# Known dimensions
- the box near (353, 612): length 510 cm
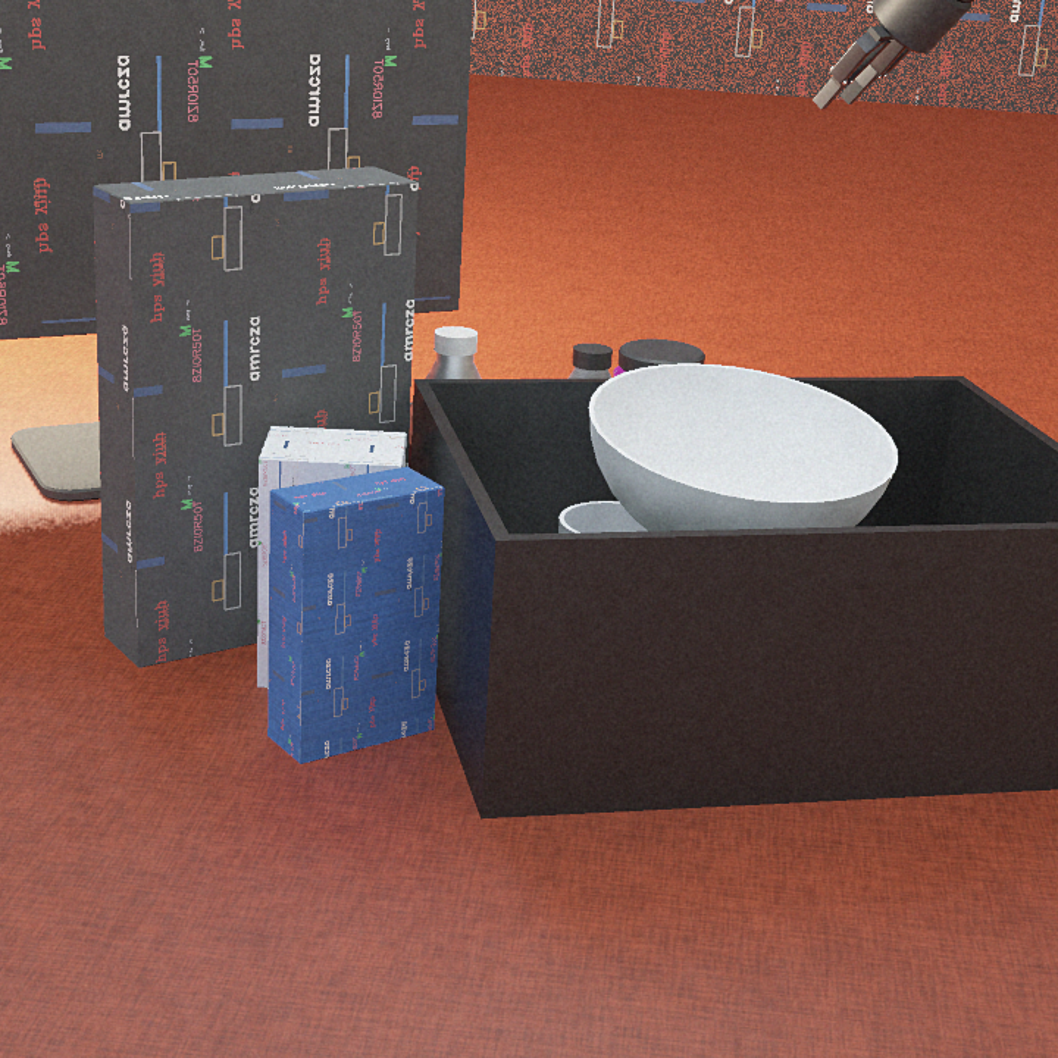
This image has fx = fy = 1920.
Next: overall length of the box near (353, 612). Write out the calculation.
510 cm can't be right, so I'll go by the picture.
Distance from the camera ≈ 114.2 cm
Endpoints: (354, 750), (356, 477)
Apparent span = sqrt((356 - 354)^2 + (750 - 477)^2) = 273 px
Physical span = distance from the camera * apparent span / focal length = 114.2 * 273 / 1920 = 16.2 cm
